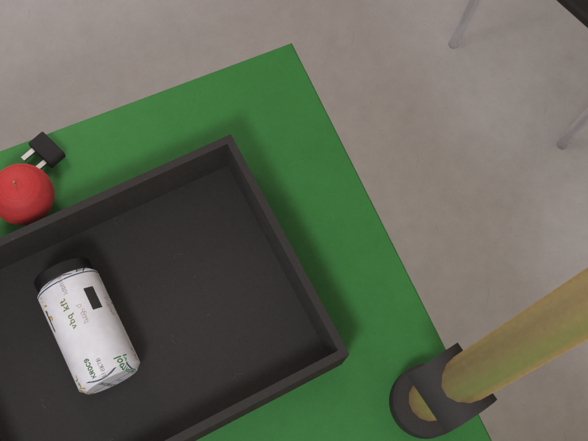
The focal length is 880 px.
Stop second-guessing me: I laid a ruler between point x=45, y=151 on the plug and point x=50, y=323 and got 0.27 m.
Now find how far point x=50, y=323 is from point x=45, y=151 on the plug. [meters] 0.27m
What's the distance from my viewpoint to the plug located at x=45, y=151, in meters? 1.285m
